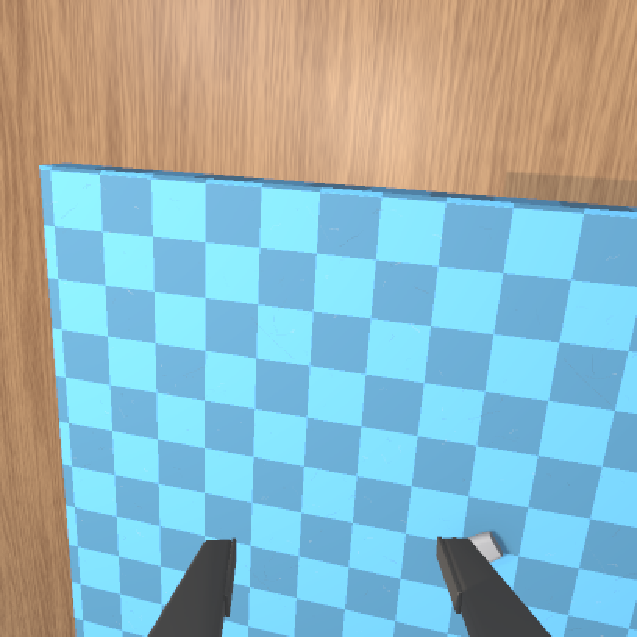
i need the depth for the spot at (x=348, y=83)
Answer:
120.9 cm
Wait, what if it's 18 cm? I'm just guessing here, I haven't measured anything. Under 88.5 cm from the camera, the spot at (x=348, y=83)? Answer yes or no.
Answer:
no
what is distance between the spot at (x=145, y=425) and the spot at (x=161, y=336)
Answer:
6 cm
